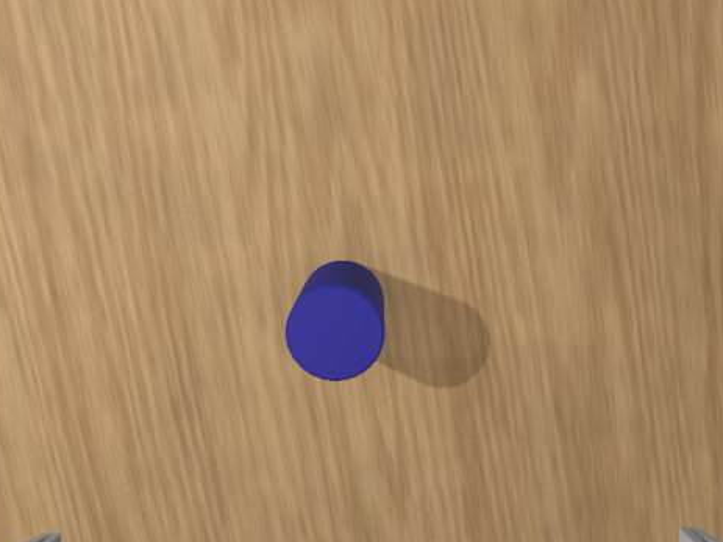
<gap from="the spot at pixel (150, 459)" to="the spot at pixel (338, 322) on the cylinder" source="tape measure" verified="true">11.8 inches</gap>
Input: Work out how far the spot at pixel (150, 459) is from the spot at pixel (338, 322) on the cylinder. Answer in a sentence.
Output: I'll go with the given 11.8 inches.
